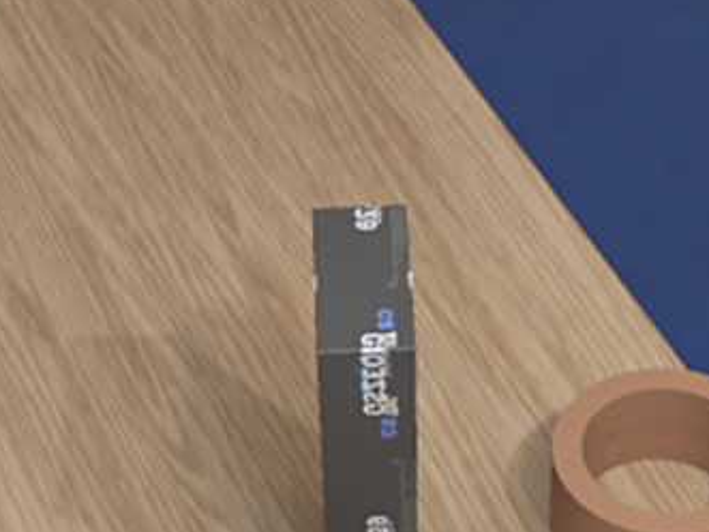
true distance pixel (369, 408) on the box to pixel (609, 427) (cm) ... 19
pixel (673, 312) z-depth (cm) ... 227
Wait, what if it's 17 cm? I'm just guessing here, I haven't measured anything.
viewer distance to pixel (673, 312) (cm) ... 227
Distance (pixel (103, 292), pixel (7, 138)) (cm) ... 14
